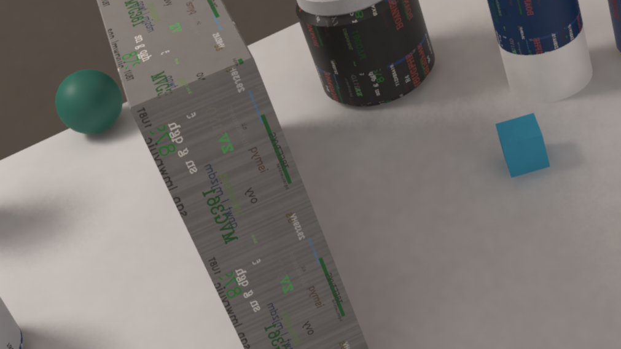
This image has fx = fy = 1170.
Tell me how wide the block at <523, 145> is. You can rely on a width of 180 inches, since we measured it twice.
That 180 inches doesn't fit this picture. I'd estimate 1.1 inches.
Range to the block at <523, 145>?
29 inches
